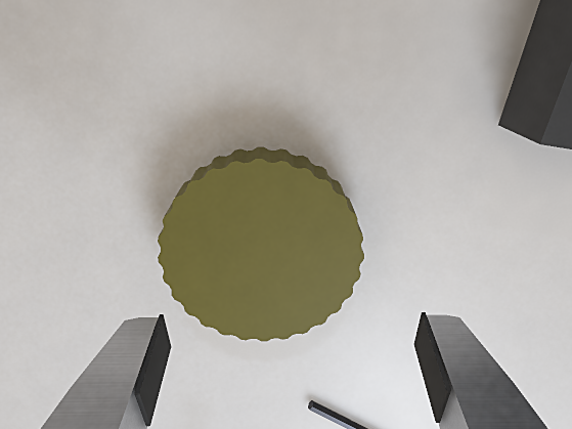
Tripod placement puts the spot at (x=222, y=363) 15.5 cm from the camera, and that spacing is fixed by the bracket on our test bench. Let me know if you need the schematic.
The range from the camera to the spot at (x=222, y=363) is 15.5 cm.
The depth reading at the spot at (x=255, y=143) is 12.4 cm.
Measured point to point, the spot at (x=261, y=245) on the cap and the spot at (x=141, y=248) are 4 cm apart.
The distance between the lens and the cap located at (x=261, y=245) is 12.4 cm.
